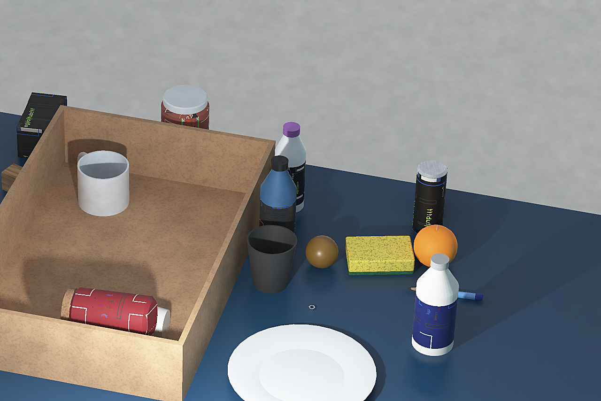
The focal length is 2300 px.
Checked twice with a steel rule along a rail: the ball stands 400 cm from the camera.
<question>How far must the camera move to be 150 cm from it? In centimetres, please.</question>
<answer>250 cm</answer>
